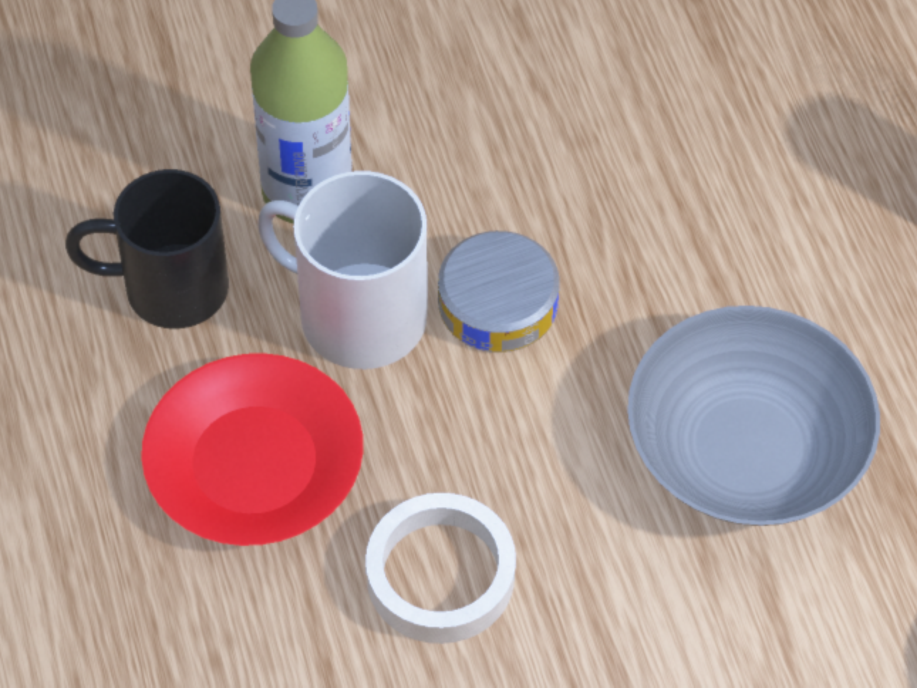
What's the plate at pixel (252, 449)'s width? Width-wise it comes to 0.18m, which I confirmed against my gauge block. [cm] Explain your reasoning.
Physical size = 18.0 cm (as stated)
No estimate is needed, so the answer is 18.0 cm.
